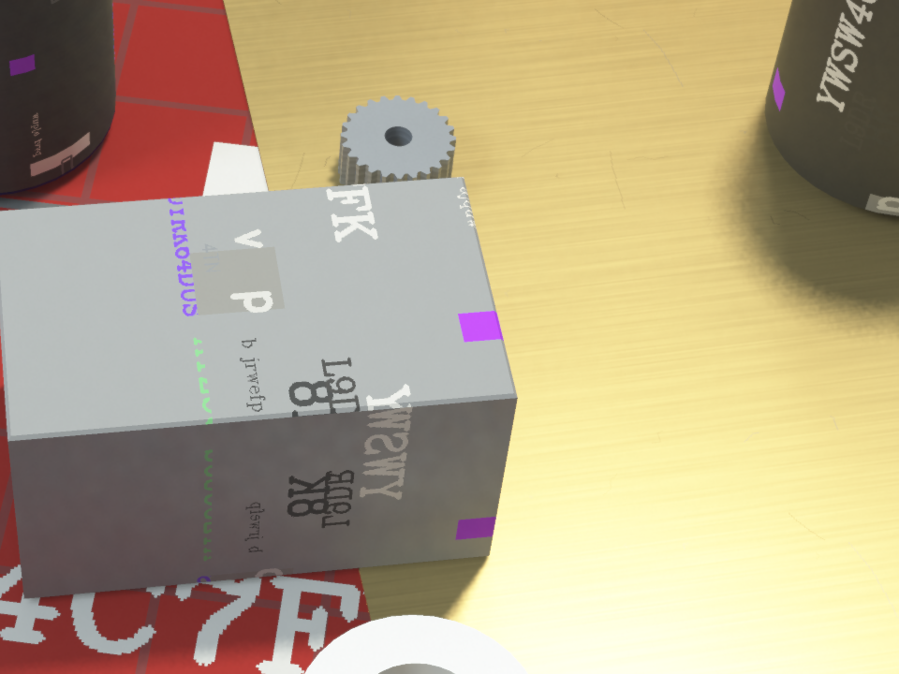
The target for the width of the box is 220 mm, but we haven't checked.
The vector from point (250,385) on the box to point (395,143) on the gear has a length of 152 mm.
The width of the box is 116 mm.
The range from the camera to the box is 528 mm.
